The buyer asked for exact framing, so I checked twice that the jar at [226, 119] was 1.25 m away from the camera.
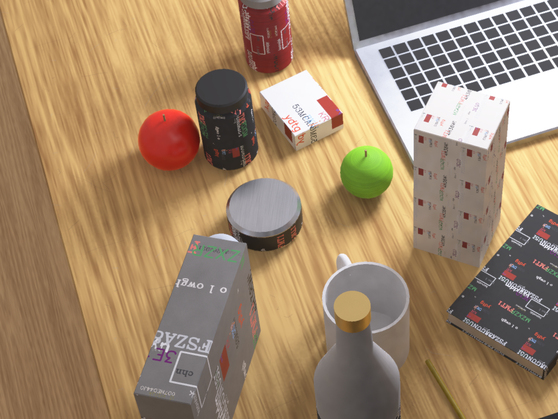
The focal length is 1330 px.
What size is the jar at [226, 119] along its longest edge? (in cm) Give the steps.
Depth = 125.0 cm (given)
Endpoints: (217, 69), (236, 168)
Apparent size = sqrt((236 - 217)**2 + (168 - 69)**2) = 101 px
Real size = depth * apparent size / focal length = 125.0 * 101 / 1330 = 9.5 cm
